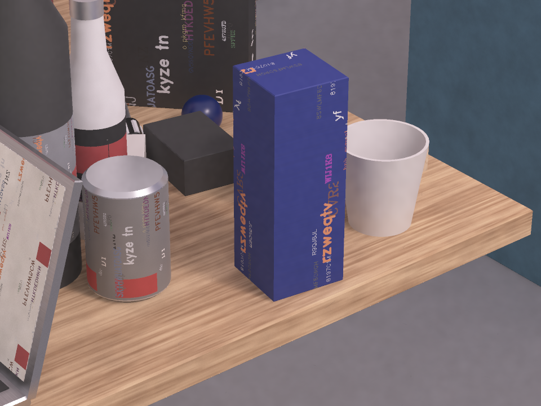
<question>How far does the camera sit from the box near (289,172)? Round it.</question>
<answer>5 feet</answer>
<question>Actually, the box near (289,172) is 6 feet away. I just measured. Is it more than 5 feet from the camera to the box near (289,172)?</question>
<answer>yep</answer>
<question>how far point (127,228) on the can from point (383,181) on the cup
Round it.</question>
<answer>1 foot</answer>
